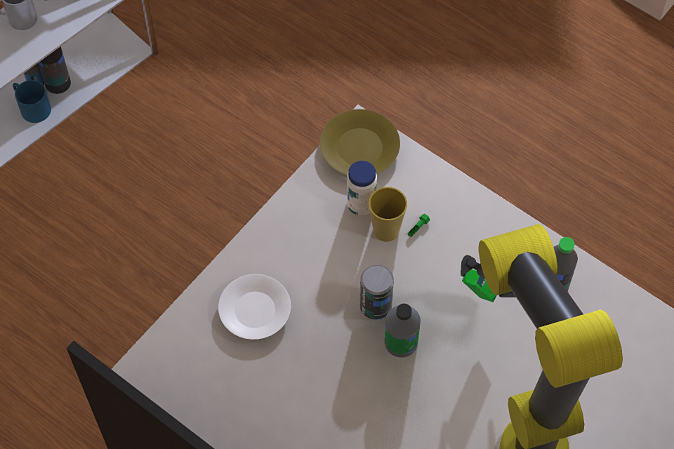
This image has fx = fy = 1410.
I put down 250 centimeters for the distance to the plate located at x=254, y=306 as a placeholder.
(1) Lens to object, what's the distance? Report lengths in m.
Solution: roughly 2.89 metres
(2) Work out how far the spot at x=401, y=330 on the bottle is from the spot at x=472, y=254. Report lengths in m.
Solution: roughly 0.3 metres
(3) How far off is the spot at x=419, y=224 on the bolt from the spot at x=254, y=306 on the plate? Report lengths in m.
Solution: roughly 0.39 metres
